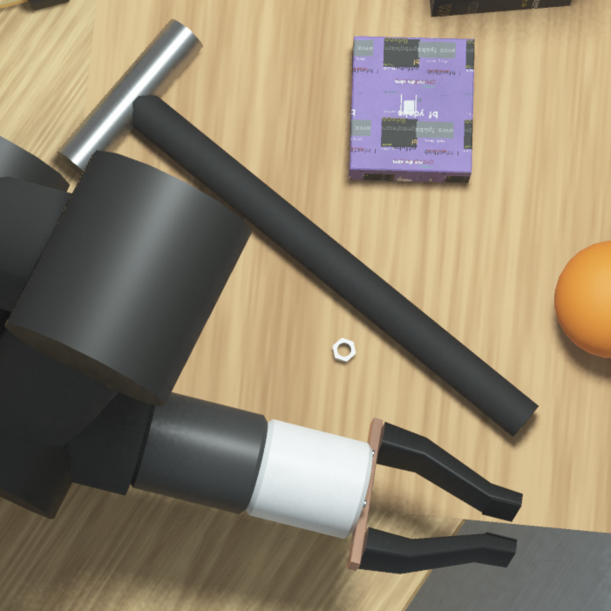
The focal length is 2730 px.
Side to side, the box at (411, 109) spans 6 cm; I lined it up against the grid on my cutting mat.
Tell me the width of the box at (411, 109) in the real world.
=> 6 cm
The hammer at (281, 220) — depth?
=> About 135 cm
